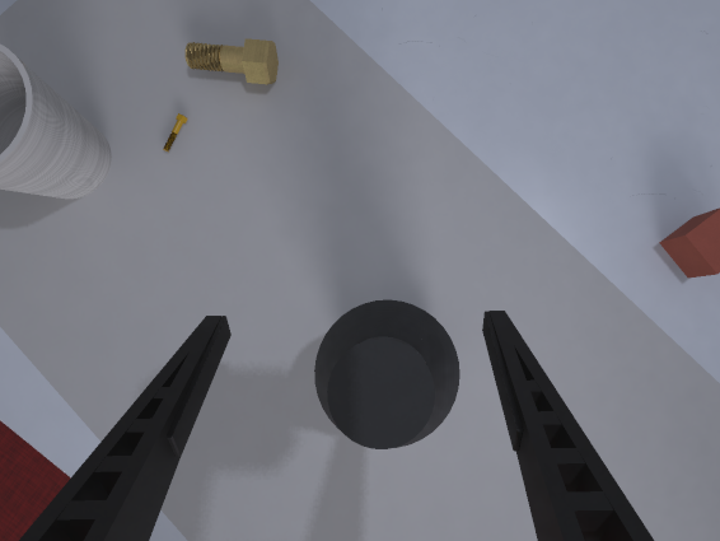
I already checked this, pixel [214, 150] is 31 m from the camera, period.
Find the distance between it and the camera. That 31 m doesn't fit this picture. I'd estimate 30.7 centimeters.
